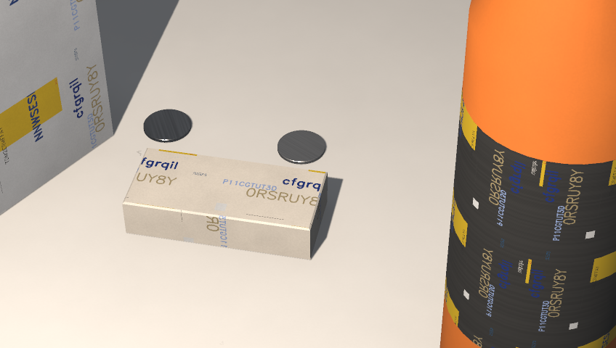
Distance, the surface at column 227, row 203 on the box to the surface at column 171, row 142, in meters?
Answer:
about 0.079 meters
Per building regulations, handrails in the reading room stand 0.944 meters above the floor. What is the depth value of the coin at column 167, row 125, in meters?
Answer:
about 0.735 meters
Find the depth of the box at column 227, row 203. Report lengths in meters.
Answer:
about 0.664 meters
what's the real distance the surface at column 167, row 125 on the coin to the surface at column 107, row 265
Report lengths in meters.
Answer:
about 0.102 meters
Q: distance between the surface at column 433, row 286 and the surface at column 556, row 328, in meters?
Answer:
about 0.11 meters
